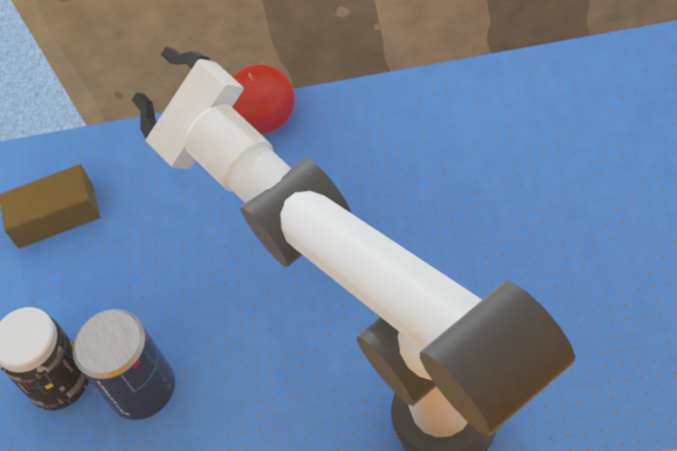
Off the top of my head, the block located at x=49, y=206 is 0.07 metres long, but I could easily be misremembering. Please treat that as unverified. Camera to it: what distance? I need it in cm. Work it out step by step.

Physical size ≈ 10.6 cm
Endpoints: (3, 223), (93, 190)
Apparent size = √((93 - 3)² + (223 - 190)²) = 96 px
Focal length ≈ 1300 px
Depth = focal length · physical size / apparent size = 1300 · 10.6 / 96 = 143.5 cm
